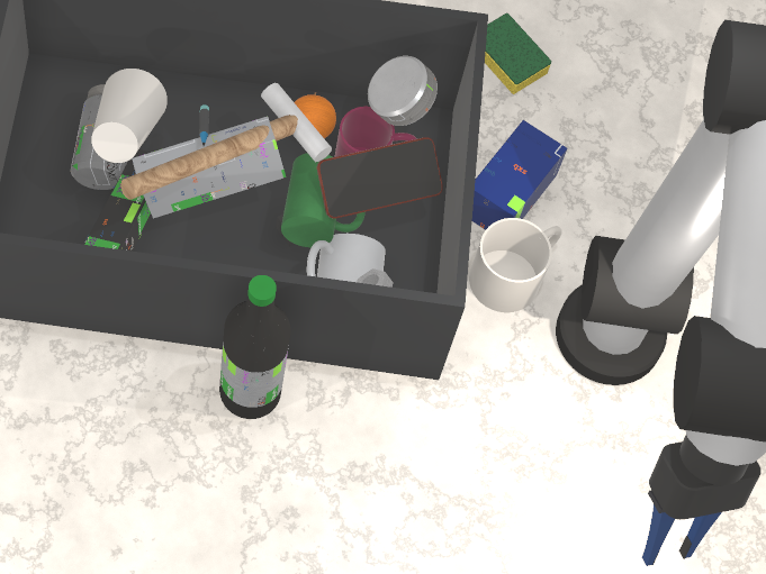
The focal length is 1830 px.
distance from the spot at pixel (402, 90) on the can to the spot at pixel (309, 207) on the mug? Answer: Approximately 0.19 metres.
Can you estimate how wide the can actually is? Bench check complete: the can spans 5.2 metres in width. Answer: Roughly 0.08 metres. The 5.2 metres figure must have the wrong number or unit.
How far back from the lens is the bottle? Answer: Approximately 2.06 metres.
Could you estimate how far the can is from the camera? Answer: Approximately 2.27 metres.
